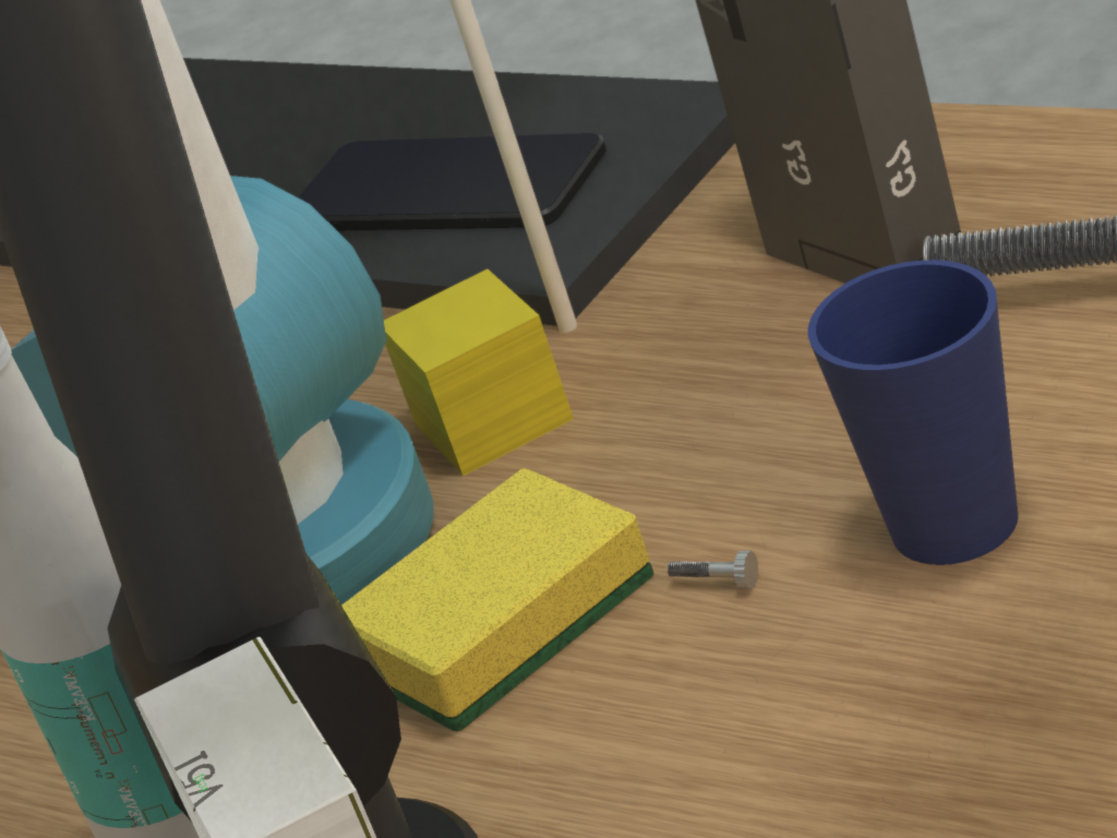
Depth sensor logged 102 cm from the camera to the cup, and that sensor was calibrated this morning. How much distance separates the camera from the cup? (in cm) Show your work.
Depth = 102.0 cm (given)
There's nothing to calculate: the depth is 102.0 cm.
